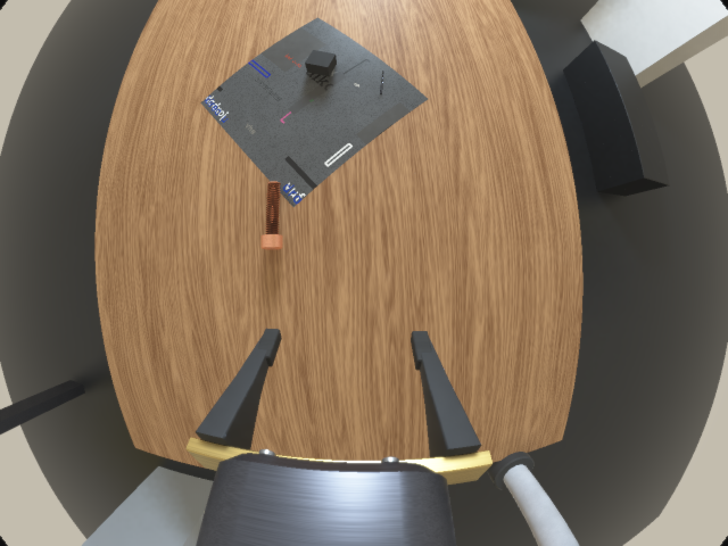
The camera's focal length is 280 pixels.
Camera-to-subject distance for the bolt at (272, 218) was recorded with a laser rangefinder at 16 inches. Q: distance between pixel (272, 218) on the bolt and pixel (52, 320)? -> 99.3 inches
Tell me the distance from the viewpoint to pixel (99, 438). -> 48.4 inches
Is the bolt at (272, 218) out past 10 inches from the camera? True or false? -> true
